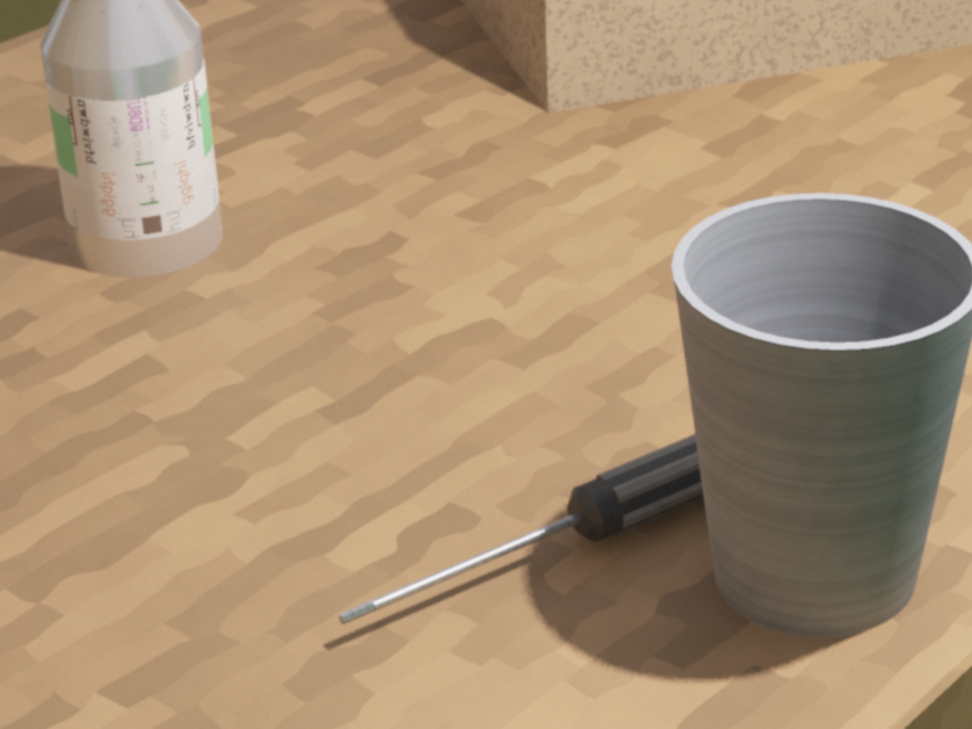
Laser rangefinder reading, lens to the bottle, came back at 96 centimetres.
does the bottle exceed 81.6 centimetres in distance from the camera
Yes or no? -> Yes.
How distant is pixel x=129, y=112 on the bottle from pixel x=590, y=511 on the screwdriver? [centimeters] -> Roughly 29.6 centimetres.
